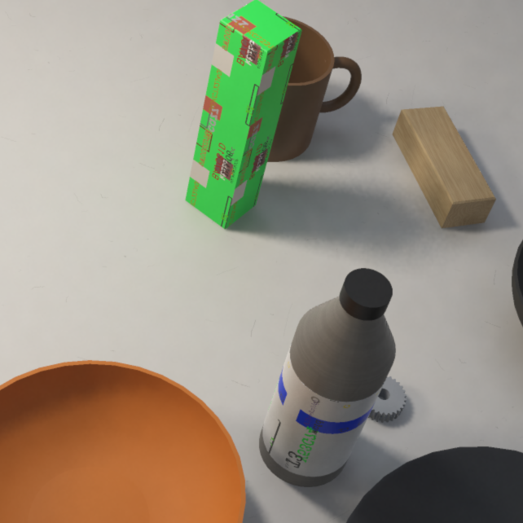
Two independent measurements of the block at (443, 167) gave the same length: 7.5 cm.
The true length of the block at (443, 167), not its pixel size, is 7.5 cm.
